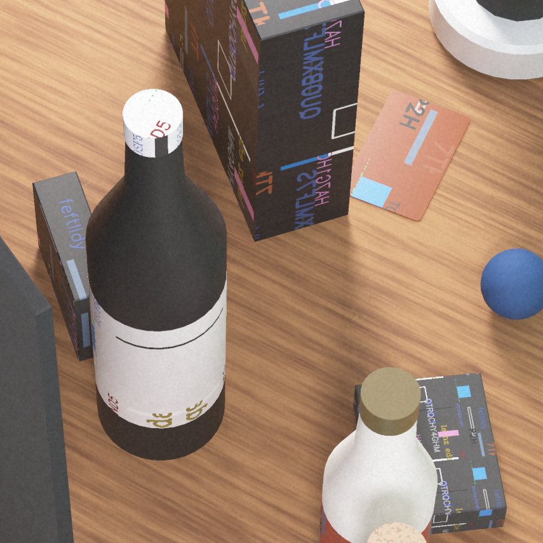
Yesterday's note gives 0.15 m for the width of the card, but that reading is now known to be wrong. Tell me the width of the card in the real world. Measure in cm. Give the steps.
Depth: about 171.4 cm
Edges: (368, 136), (443, 173)
Span in the image = sqrt((443 - 368)^2 + (173 - 136)^2) = 84 px
Focal length: about 2730 px
Actual span = depth * span in the image / focal length = 171.4 * 84 / 2730 = 5.3 cm
